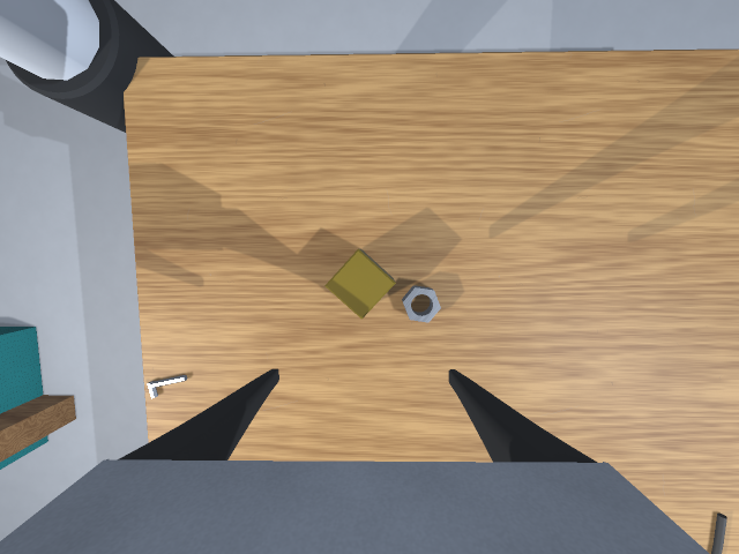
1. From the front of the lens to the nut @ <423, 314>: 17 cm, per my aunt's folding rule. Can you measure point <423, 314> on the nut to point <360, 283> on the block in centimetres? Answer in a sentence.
Measured point to point, point <423, 314> on the nut and point <360, 283> on the block are 4.4 cm apart.
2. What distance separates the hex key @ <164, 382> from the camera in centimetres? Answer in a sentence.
Seen from the camera, the hex key @ <164, 382> lies at a depth of 18.2 cm.
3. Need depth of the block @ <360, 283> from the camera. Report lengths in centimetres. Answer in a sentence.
The z-distance from the camera to the block @ <360, 283> is 15 cm.
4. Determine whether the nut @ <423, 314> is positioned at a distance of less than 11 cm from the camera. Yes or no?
No.
